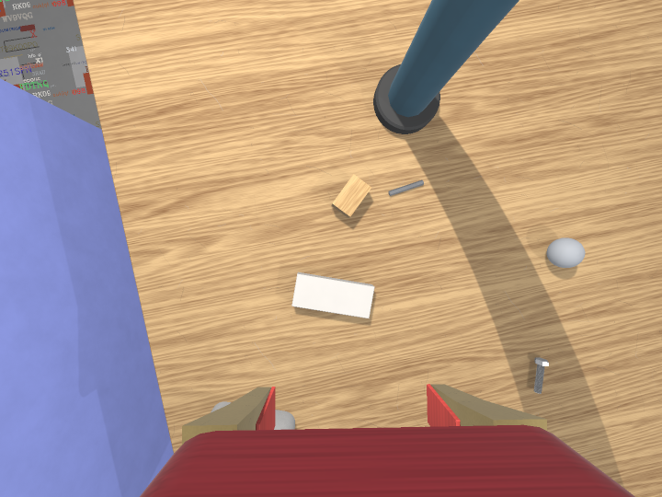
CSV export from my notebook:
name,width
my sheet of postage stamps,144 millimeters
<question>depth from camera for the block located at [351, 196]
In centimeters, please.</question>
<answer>About 40 cm.</answer>
